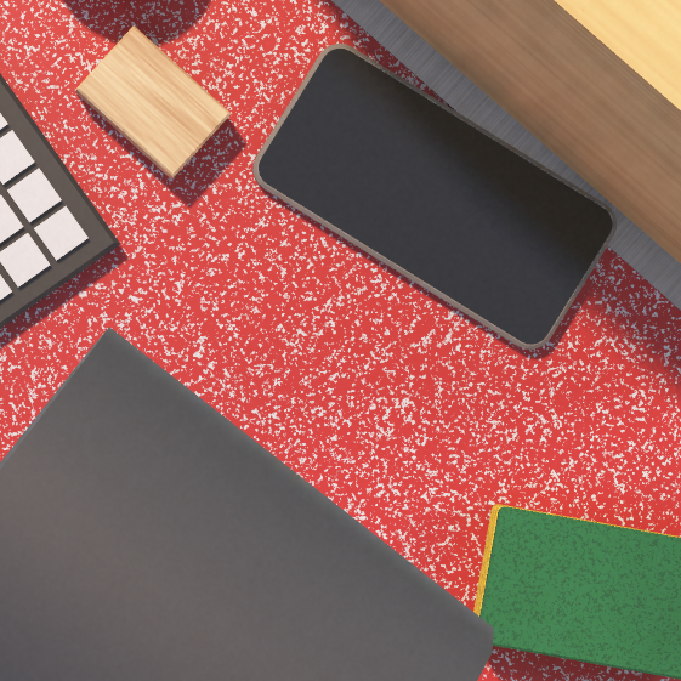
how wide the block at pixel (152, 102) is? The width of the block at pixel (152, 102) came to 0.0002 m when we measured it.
I think there's been a mix-up: it looks like 0.04 m, not 0.0002 m.

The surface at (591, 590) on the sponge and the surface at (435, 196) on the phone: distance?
0.17 m.

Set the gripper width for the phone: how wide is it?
0.07 m.

